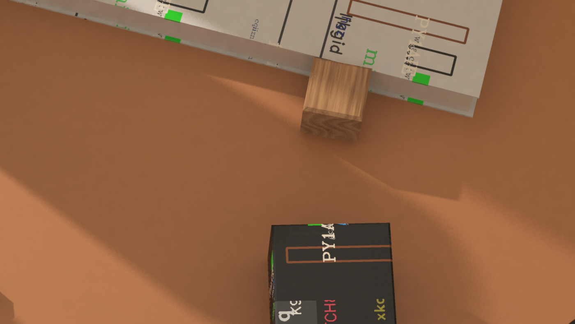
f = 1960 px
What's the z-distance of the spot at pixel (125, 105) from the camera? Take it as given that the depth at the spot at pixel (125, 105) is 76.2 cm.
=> 76.2 cm
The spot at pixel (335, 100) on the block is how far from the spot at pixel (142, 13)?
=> 8.3 cm
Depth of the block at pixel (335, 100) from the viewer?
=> 74.2 cm
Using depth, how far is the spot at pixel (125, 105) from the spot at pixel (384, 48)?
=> 10.3 cm
